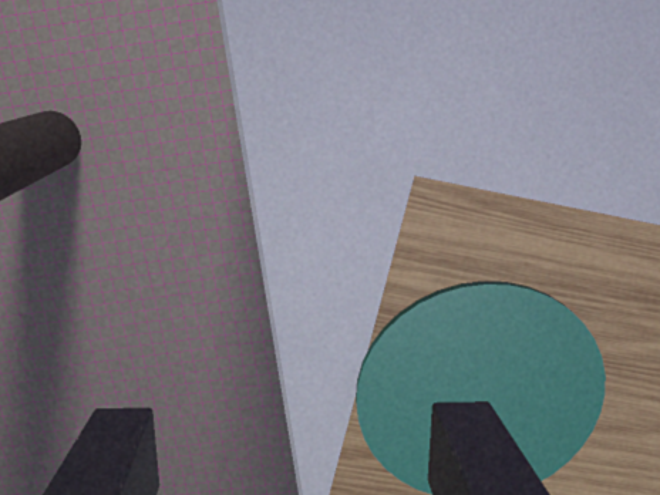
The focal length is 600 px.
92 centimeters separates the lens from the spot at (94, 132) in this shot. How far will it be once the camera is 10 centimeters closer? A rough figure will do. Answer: It works out to 82 centimeters.
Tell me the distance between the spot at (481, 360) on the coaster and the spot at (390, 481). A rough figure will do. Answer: 7 centimeters
